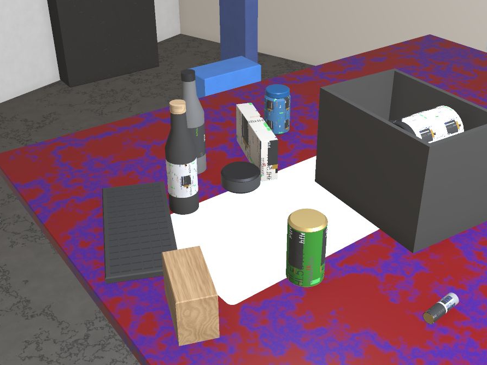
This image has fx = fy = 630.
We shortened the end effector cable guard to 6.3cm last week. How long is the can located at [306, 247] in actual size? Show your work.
Depth ≈ 105.5 cm
Opposite edges: (304, 287), (308, 209)
Size in pixels = √((308 - 304)² + (287 - 209)²) = 78 px
Actual size = depth · size in pixels / focal length = 105.5 · 78 / 630 = 13.1 cm
